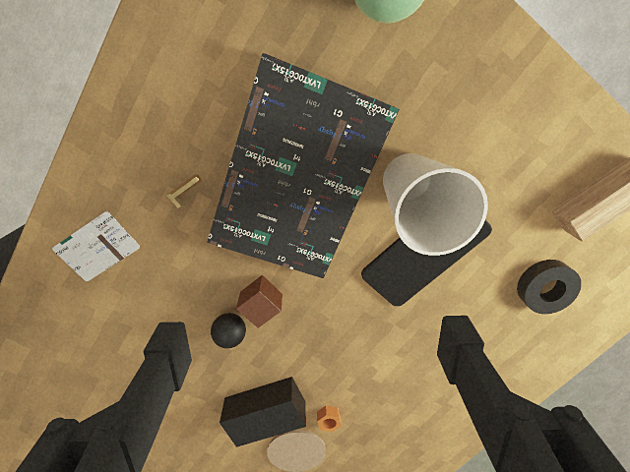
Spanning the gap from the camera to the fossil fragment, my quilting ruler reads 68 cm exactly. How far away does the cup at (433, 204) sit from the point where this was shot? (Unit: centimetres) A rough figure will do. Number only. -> 40
